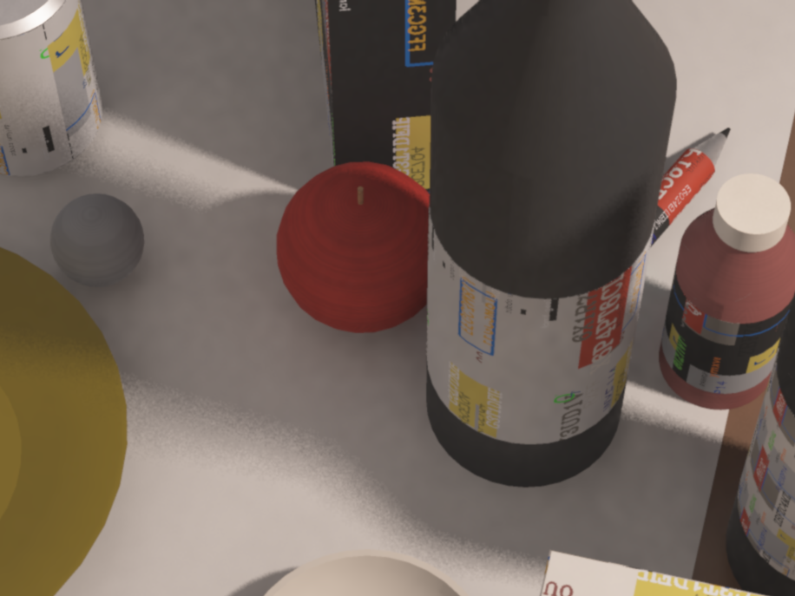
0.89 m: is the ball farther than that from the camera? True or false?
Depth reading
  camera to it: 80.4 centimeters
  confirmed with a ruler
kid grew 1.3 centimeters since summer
False.
